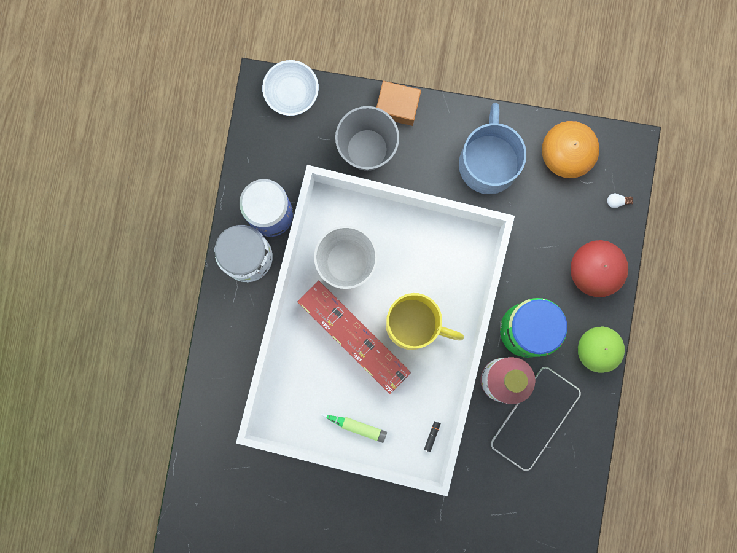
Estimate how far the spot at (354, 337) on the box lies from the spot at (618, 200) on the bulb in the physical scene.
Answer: 0.43 metres
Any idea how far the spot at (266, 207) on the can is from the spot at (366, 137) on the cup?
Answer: 0.22 metres
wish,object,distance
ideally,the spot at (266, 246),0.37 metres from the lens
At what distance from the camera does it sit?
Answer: 1.61 metres
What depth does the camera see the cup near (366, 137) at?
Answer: 1.71 metres
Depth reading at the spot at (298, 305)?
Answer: 1.69 metres
